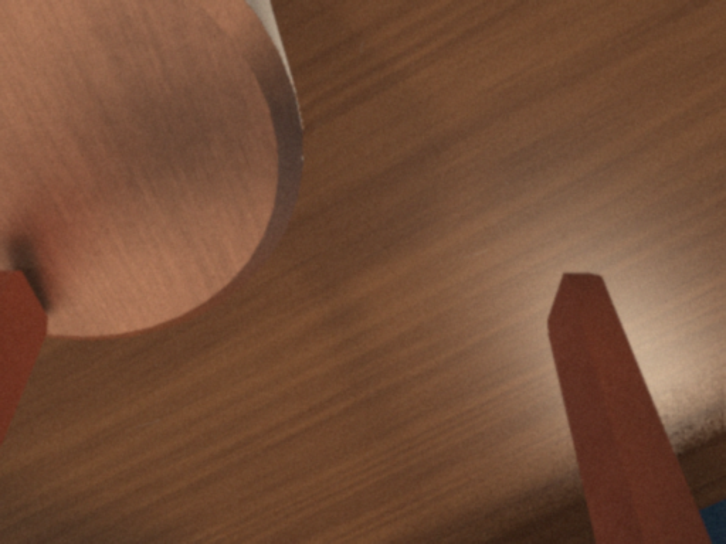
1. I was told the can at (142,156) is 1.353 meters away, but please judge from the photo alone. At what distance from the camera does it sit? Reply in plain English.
It's 0.09 meters away.
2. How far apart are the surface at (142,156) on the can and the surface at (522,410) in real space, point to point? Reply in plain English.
My estimate is 0.262 meters.
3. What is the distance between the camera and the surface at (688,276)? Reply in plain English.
I'd estimate 0.286 meters.
